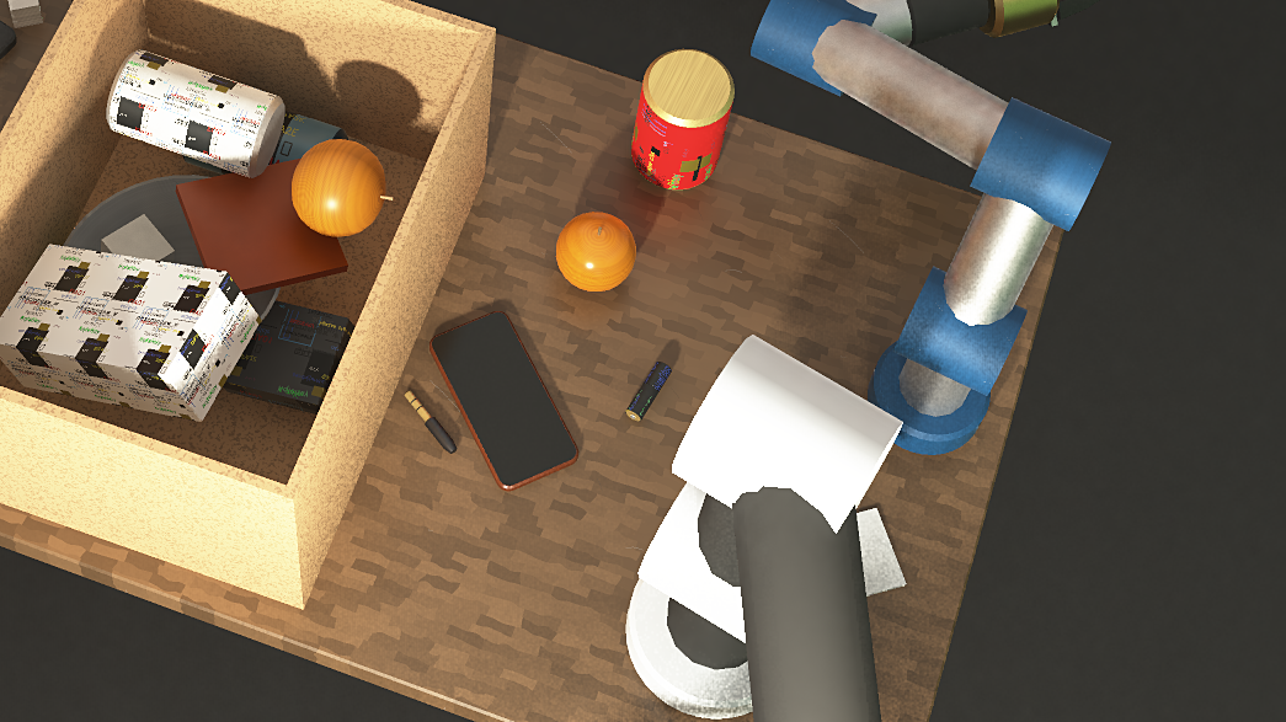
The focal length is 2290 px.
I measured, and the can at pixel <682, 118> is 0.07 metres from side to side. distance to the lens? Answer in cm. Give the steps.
Physical span = 7.0 cm, as given
Endpoints: (637, 108), (725, 130)
Span in the image = √((725 − 637)² + (130 − 108)²) = 91 px
Distance = focal length × physical span ÷ span in the image = 2290 × 7.0 ÷ 91 = 176.2 cm
